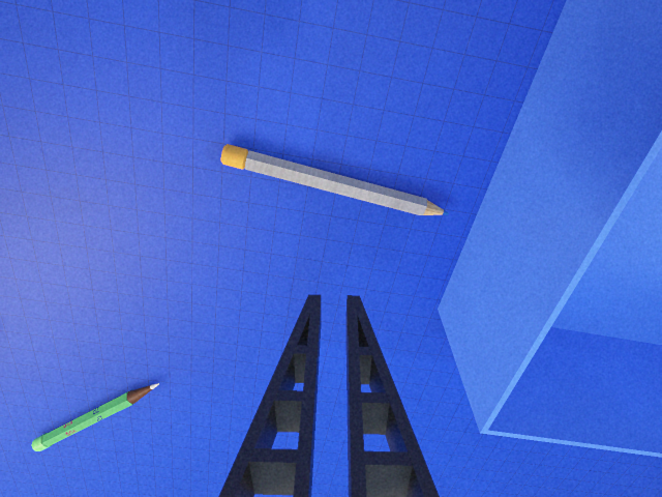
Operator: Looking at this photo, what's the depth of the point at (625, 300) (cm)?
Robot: 21.5 cm
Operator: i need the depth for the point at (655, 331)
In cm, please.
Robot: 22.6 cm
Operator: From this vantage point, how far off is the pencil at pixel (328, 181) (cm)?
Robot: 17.7 cm
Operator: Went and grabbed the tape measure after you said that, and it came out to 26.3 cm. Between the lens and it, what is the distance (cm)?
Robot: 26.3 cm
